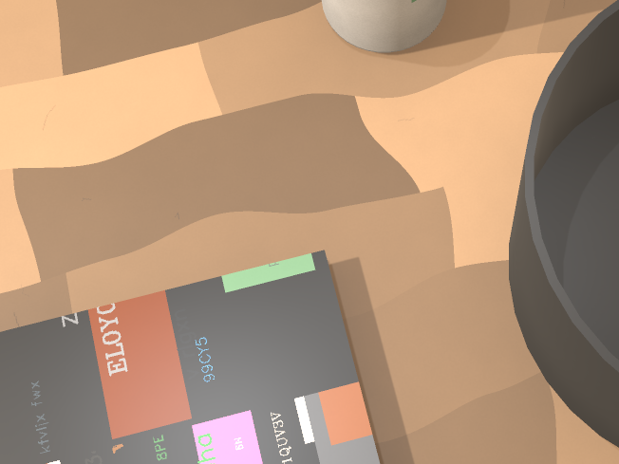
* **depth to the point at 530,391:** 0.499 m
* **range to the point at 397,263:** 0.518 m
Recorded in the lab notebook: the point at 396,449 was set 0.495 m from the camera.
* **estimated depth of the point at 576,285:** 0.506 m
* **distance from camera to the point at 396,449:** 0.495 m
